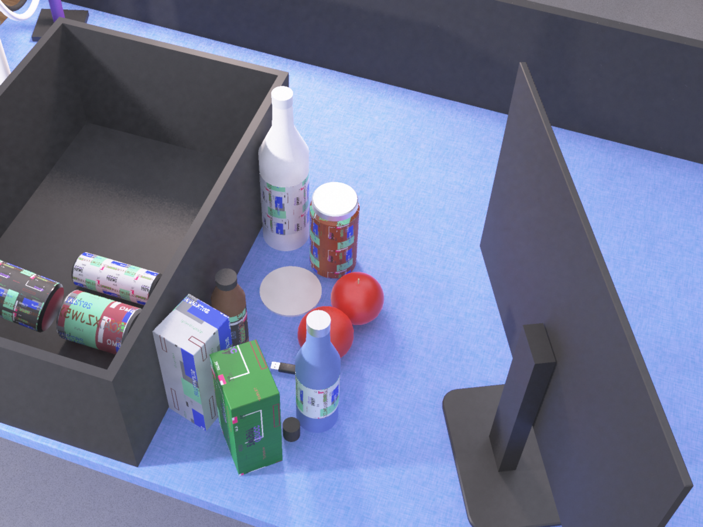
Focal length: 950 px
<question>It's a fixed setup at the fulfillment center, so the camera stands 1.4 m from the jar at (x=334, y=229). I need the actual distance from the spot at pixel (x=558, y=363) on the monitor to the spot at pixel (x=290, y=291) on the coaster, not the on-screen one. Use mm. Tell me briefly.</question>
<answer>Straight line: 520 millimetres.</answer>
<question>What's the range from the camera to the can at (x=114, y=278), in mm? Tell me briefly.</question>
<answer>Depth: 1418 millimetres.</answer>
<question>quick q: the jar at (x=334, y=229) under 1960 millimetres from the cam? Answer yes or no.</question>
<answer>Yes.</answer>
